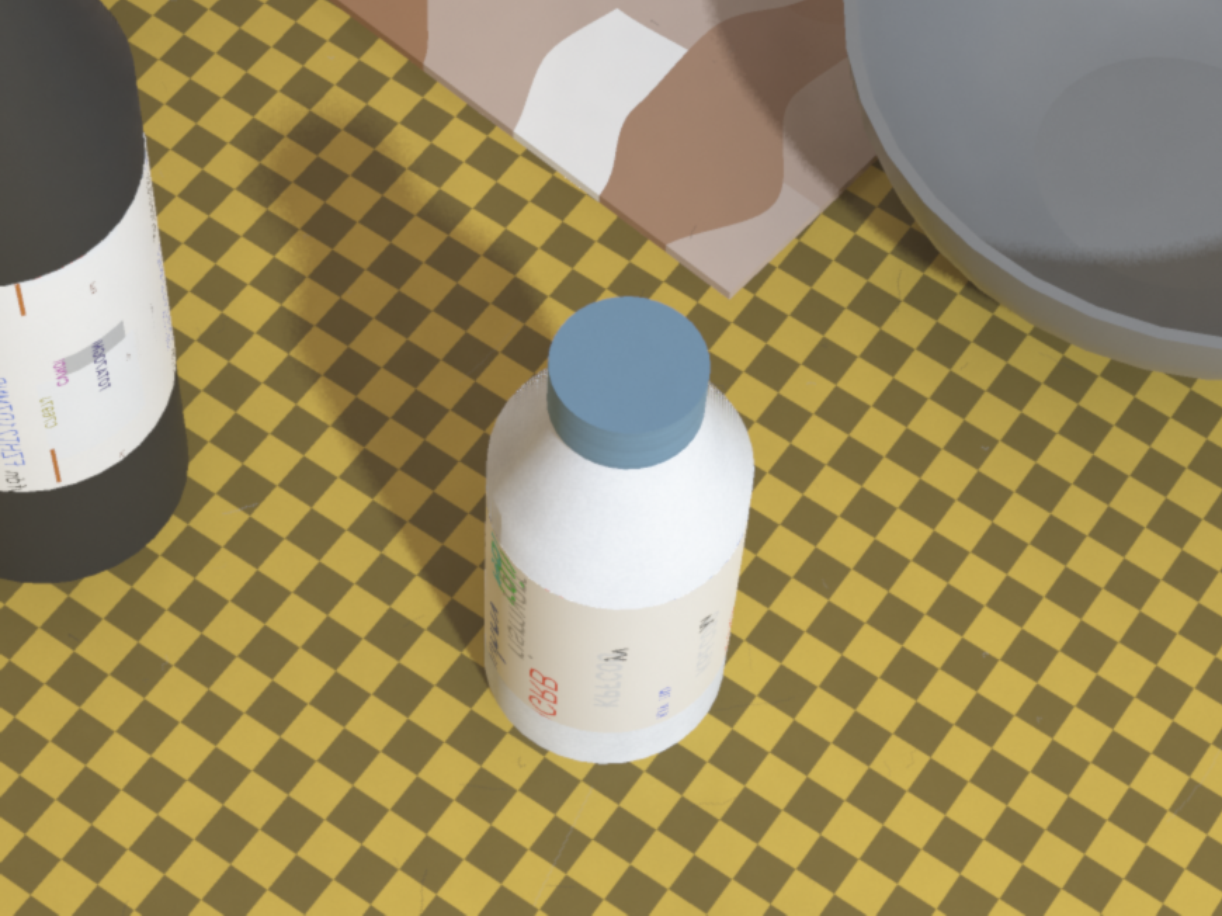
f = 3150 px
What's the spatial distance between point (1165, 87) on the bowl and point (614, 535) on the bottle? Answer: Around 23.7 cm.
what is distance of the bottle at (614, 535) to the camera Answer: 59.4 cm, roughly.
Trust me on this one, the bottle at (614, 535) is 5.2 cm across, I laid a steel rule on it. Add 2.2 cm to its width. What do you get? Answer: That comes to 7.4 cm.
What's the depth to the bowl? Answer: Depth: 79.4 cm.
